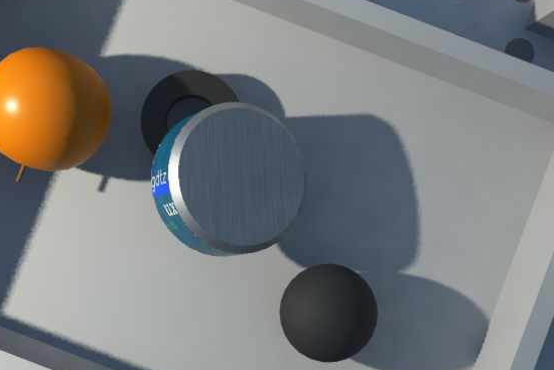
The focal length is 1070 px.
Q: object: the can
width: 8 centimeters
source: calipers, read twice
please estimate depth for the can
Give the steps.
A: Actual span = 8.0 cm (your figure)
Edge pixels: (160, 216), (299, 147)
Span in pixels = √((299 − 160)² + (216 − 147)²) = 155 px
Distance from the camera = focal length × actual span ÷ span in pixels = 1070 × 8.0 ÷ 155 = 55.2 cm
